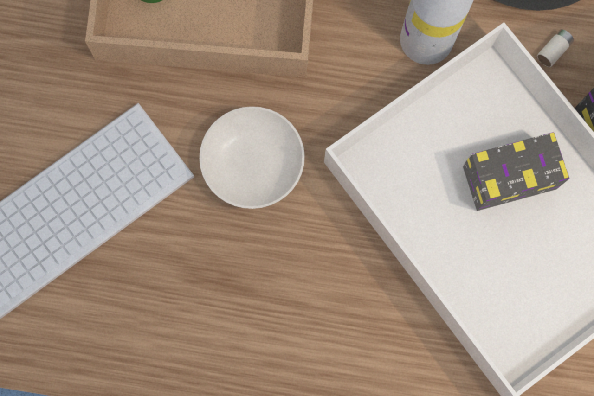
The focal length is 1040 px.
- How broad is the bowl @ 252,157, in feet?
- For the bowl @ 252,157, the width is 0.5 ft.
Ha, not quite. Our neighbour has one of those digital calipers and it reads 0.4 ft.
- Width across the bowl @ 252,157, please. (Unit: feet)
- The width across the bowl @ 252,157 works out to 0.4 ft.
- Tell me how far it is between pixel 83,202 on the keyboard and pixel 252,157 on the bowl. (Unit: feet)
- Between pixel 83,202 on the keyboard and pixel 252,157 on the bowl, the distance is 0.7 ft.
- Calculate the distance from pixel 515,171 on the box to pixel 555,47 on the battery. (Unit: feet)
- A straight line from pixel 515,171 on the box to pixel 555,47 on the battery would be 0.6 ft long.
